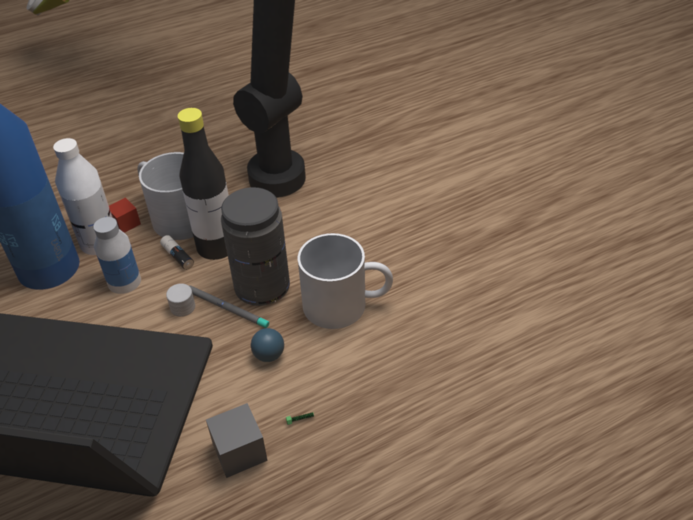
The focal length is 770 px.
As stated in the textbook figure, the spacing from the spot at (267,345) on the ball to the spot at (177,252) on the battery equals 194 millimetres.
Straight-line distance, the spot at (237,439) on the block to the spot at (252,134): 518 millimetres.
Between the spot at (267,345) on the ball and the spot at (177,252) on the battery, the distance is 194 millimetres.
